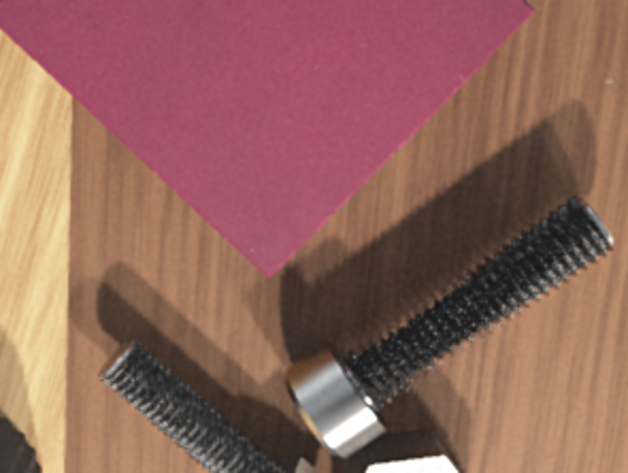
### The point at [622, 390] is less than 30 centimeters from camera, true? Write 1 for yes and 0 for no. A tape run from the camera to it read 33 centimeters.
0

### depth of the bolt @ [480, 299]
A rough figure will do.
29 centimeters

